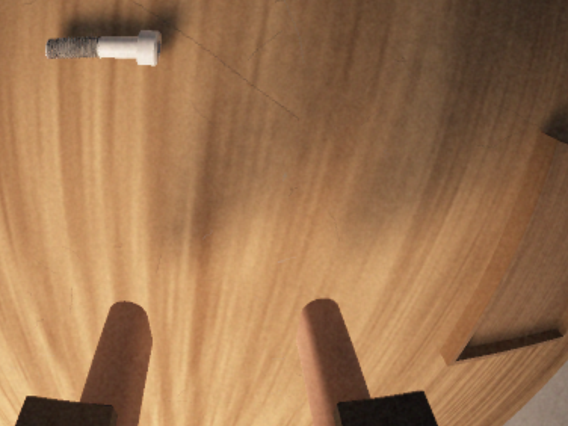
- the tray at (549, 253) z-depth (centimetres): 15
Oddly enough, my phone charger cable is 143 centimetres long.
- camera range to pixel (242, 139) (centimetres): 10
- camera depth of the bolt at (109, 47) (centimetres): 7
